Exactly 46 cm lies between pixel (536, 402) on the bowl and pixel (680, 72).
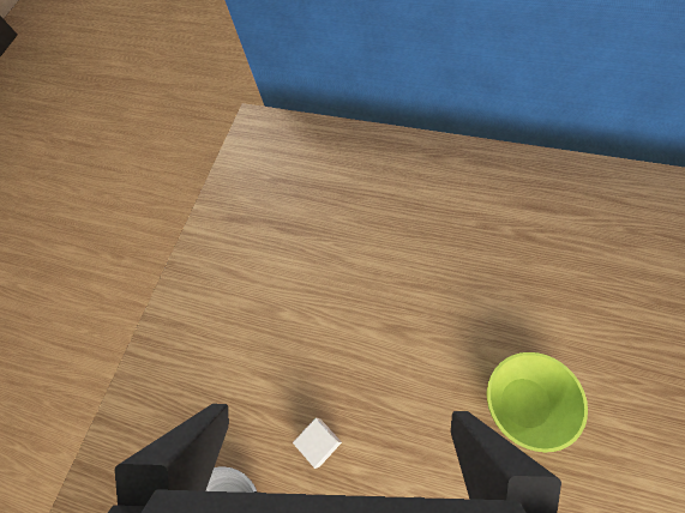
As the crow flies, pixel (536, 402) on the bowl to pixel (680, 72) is 46 cm.
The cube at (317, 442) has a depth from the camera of 43.7 cm.
